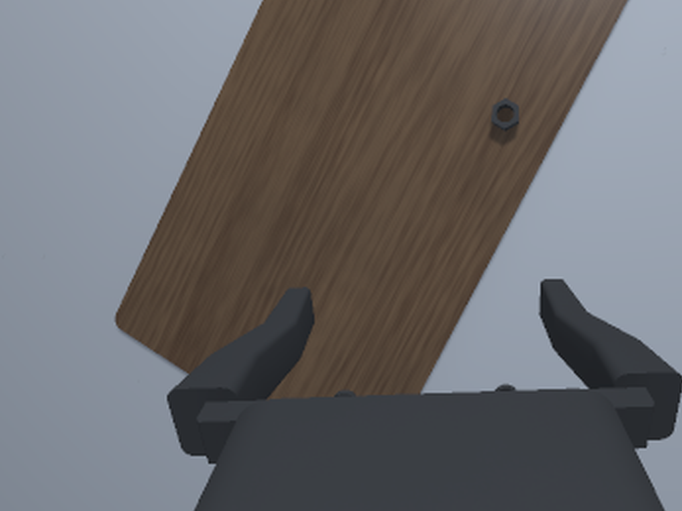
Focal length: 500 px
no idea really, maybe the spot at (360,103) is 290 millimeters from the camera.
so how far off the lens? That's 323 millimeters.
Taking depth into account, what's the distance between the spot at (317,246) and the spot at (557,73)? It's about 188 millimeters.
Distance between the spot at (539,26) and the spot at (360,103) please About 122 millimeters.
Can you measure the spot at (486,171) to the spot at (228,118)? Just about 182 millimeters.
